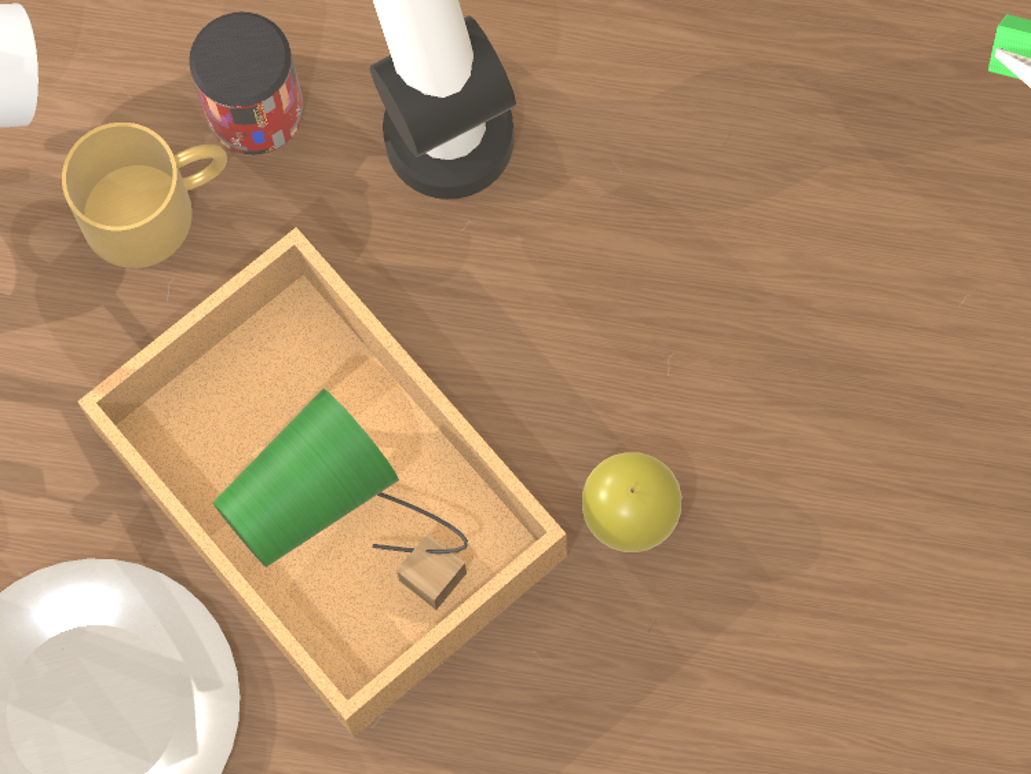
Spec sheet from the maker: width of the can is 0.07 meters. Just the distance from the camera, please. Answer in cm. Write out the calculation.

Physical size: about 7.0 cm (given)
Opposite edges: (199, 99), (293, 67)
Size in pixels = sqrt((293 - 199)^2 + (99 - 67)^2) = 99 px
Focal length: about 3110 px
Distance = focal length * physical size / size in pixels = 3110 * 7.0 / 99 = 219.9 cm
